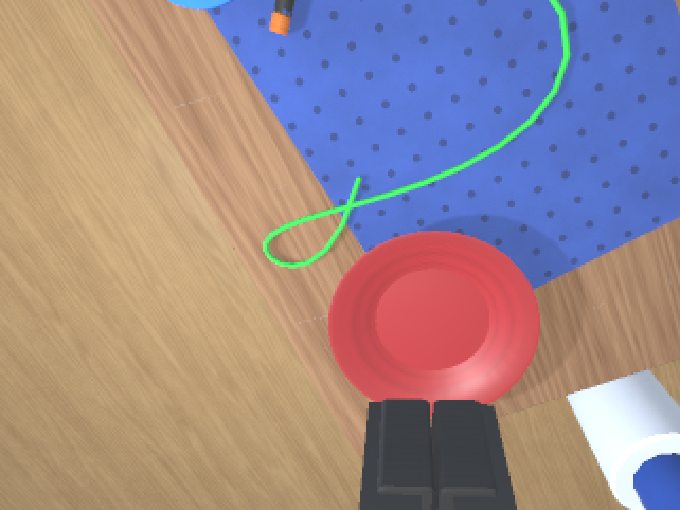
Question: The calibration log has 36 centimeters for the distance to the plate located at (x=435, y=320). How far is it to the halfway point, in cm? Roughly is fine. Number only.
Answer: 18

